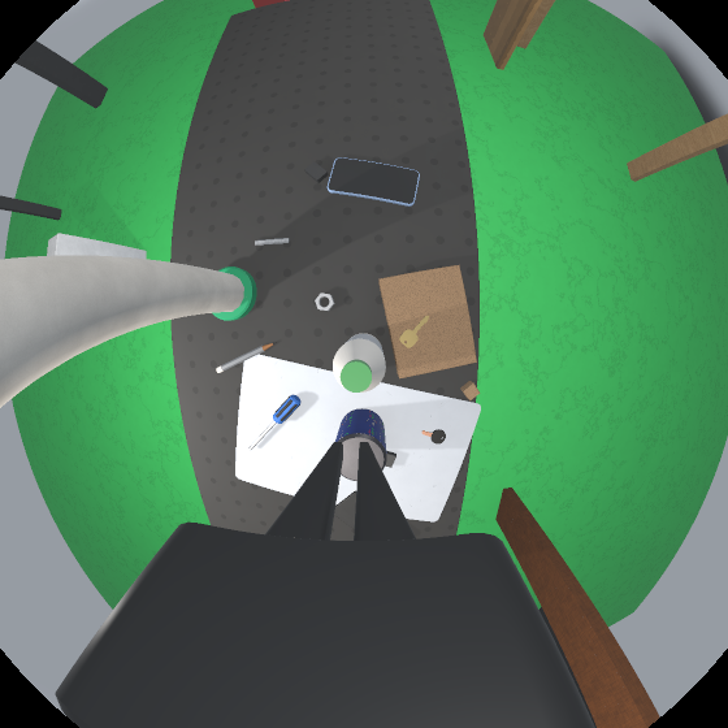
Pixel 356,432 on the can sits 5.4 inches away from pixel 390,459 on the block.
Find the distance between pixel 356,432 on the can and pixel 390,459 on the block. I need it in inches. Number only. 5.4
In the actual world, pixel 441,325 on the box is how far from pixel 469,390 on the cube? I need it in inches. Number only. 4.7
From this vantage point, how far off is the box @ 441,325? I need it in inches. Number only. 15.7
